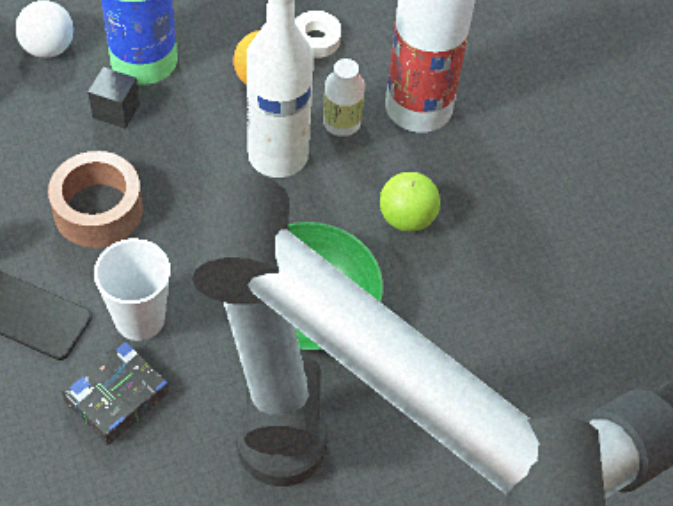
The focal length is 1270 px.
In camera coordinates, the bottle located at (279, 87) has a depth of 5ft.
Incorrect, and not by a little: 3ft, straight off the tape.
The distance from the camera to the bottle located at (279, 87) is 3ft.
